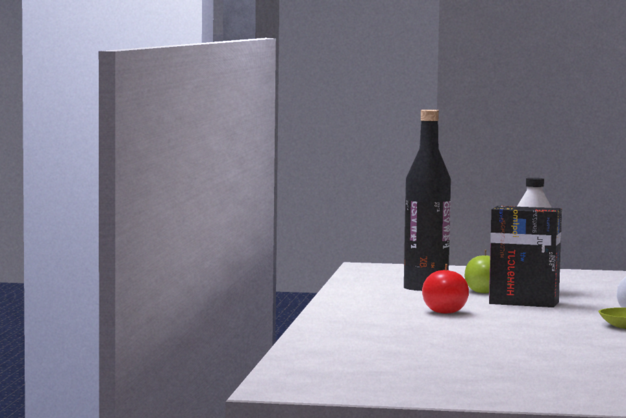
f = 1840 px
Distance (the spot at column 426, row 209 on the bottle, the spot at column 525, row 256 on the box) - 0.22 meters
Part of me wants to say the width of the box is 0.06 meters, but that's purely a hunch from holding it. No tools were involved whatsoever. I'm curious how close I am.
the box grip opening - 0.11 meters
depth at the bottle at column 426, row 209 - 3.08 meters
